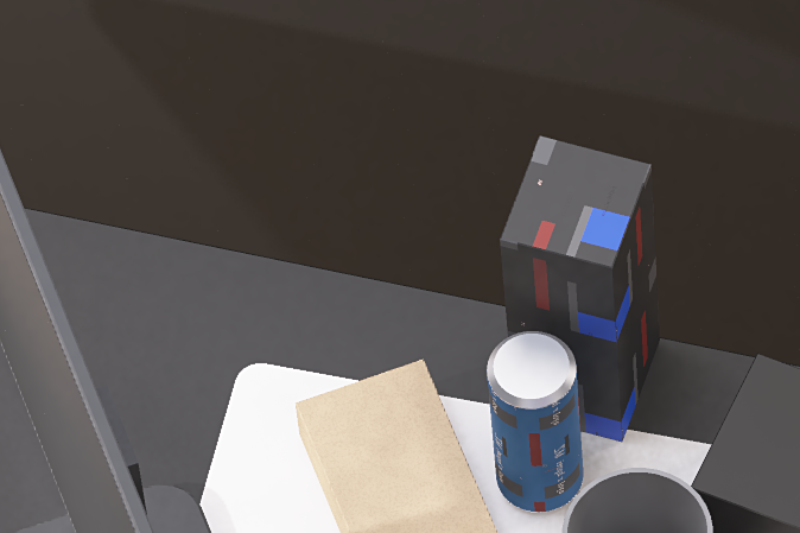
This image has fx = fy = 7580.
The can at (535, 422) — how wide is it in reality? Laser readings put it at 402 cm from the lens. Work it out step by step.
Depth = 402.0 cm (from the question)
Edges: (491, 424), (578, 419)
Size in pixels = sqrt((578 - 491)^2 + (424 - 419)^2) = 87 px
Actual size = depth * size in pixels / focal length = 402.0 * 87 / 7580 = 4.6 cm
